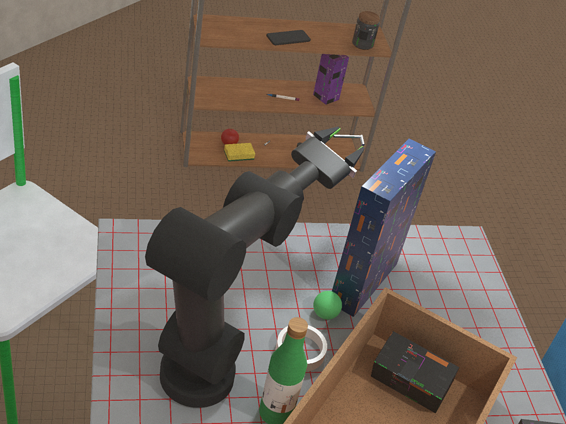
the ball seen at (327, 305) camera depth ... 157 centimeters.
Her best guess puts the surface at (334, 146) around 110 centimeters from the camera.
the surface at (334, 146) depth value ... 351 centimeters.
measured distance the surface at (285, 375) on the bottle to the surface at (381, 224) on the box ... 32 centimeters.
